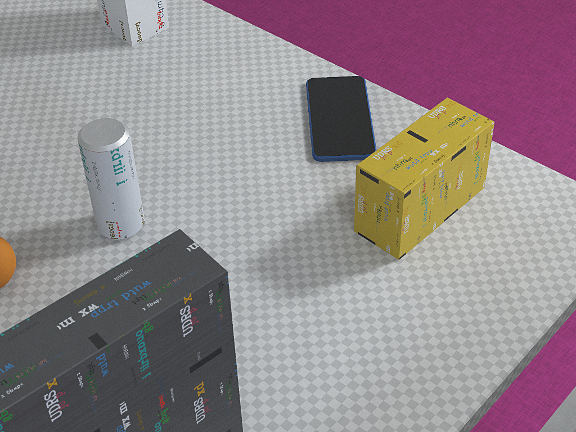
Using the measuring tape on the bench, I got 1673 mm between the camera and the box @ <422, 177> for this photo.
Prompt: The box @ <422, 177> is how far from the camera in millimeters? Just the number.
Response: 1673

